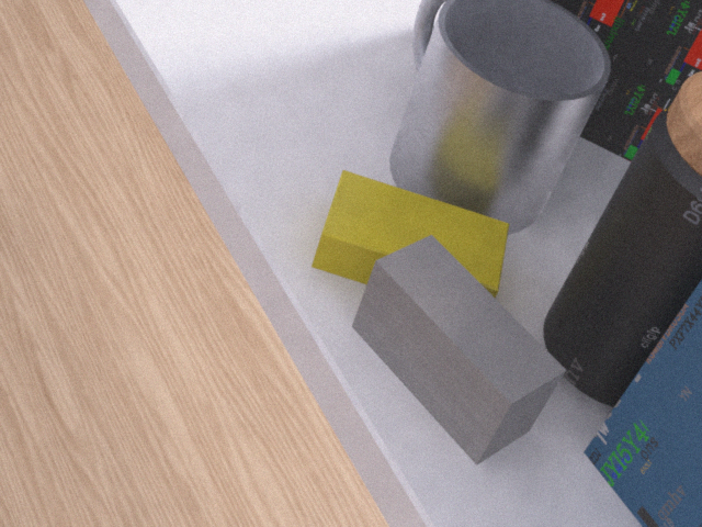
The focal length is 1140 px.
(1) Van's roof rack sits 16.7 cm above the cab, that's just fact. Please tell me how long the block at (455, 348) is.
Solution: My estimate is 9.2 cm.
